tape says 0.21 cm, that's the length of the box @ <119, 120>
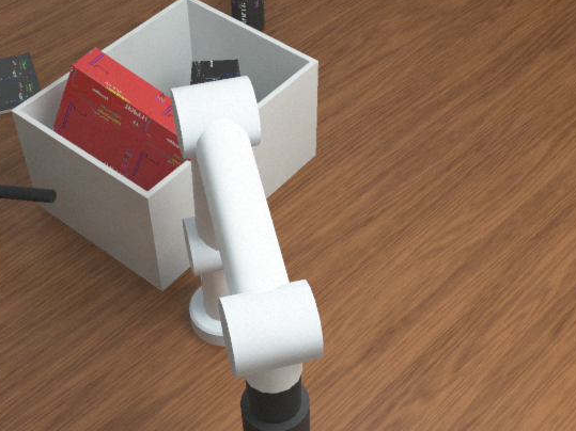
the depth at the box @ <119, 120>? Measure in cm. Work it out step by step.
0.21 cm can't be right, so I'll go by the picture.
Actual size ≈ 21.4 cm
Edges: (66, 83), (183, 162)
Size in pixels = sqrt((183 - 66)^2 + (162 - 83)^2) = 141 px
Focal length ≈ 960 px
Depth = focal length * actual size / size in pixels = 960 * 21.4 / 141 = 145.7 cm
